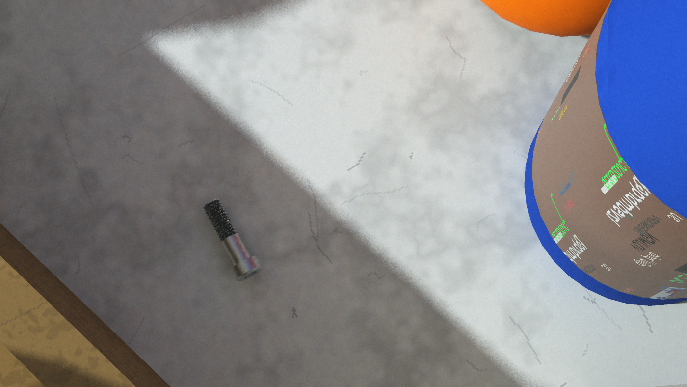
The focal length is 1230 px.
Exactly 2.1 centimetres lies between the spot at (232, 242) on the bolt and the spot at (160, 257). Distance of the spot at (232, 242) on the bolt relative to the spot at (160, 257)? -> 2.1 centimetres, going by the figure you gave.
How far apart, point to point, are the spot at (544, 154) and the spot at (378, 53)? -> 6.5 centimetres
